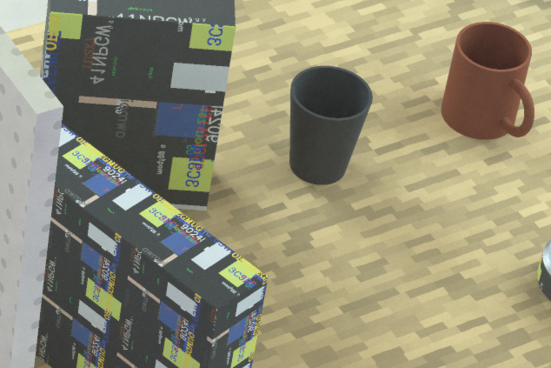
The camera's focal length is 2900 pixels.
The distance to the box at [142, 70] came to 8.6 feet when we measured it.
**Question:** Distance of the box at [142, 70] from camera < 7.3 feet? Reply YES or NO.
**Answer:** NO

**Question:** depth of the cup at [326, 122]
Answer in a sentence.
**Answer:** That's 8.9 feet.

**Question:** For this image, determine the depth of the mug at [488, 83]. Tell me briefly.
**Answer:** 9.3 feet from the camera.

